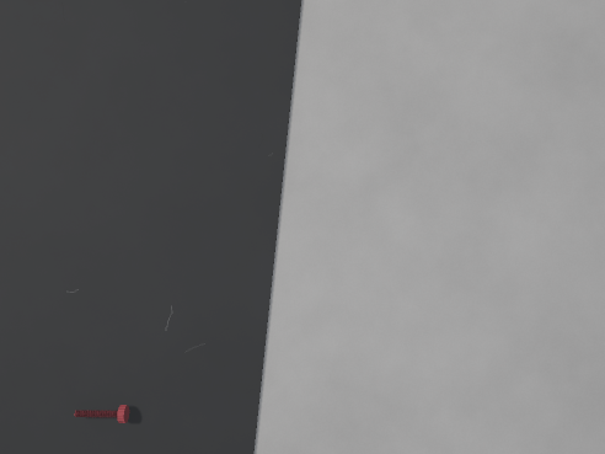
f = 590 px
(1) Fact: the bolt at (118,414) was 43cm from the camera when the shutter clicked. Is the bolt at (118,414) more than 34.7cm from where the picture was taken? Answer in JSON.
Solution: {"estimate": true}
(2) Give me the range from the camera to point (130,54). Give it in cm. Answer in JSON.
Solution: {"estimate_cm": 45.3}
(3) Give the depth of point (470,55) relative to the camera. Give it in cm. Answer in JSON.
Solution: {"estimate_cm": 44.3}
